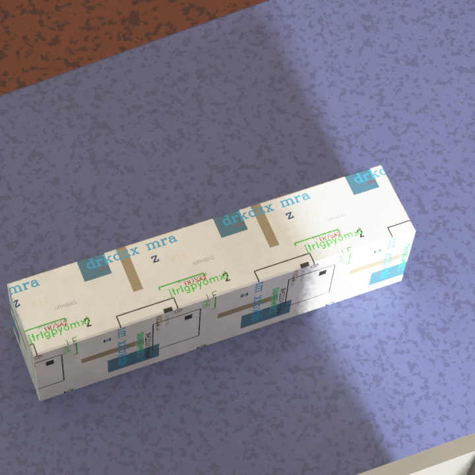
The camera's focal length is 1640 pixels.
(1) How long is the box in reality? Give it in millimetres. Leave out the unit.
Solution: 184
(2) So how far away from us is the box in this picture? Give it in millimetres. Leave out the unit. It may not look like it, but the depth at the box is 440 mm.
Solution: 440
